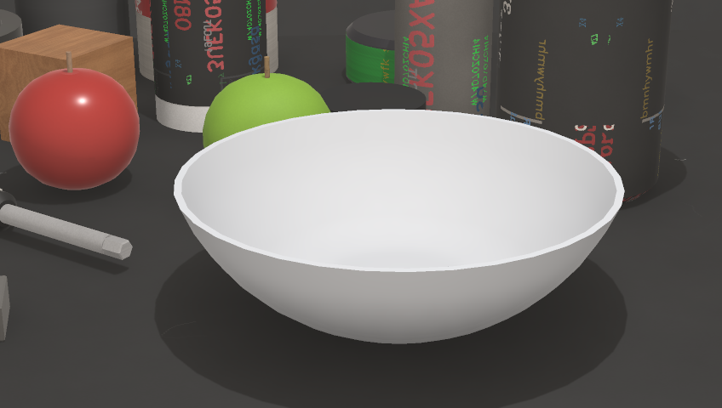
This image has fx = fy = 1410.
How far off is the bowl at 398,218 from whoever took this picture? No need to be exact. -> 25 inches
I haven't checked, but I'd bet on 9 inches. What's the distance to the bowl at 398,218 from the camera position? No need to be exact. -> 25 inches
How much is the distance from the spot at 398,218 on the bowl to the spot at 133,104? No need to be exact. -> 6 inches
